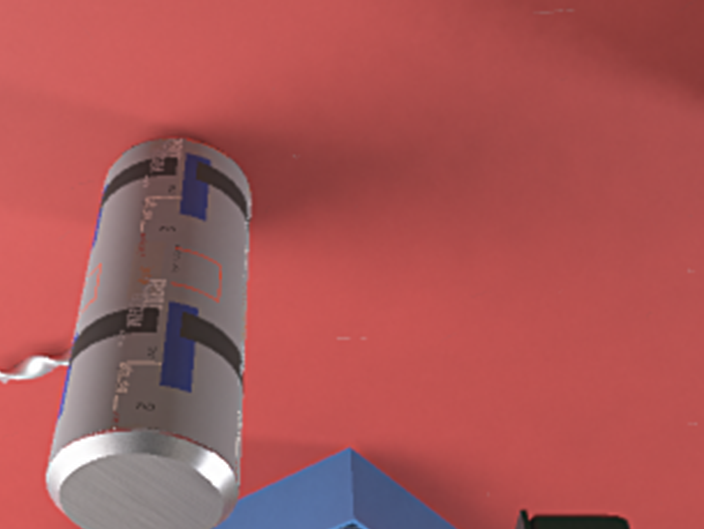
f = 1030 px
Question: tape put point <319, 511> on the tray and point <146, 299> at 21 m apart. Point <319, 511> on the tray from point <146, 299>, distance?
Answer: Roughly 21 centimetres. The 21 m figure must have the wrong number or unit.

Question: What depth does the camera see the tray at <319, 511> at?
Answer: About 47.4 centimetres.

